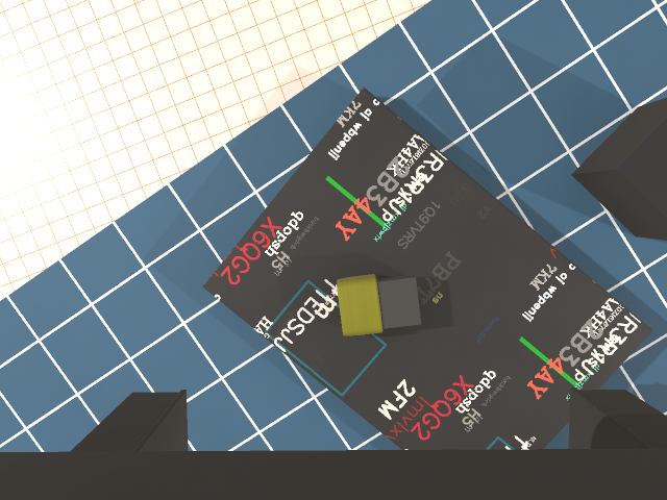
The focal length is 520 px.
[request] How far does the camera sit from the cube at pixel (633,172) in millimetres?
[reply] 210
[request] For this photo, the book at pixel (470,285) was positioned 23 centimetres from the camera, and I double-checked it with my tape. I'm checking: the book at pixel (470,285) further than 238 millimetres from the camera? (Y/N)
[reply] N
